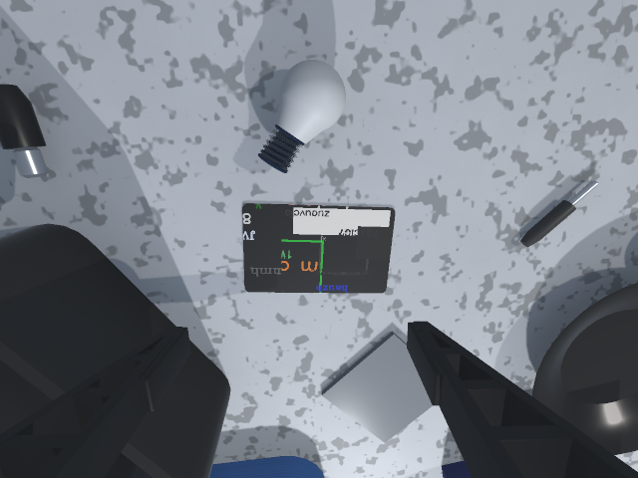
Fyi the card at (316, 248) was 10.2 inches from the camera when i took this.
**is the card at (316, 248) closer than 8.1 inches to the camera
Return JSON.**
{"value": false}

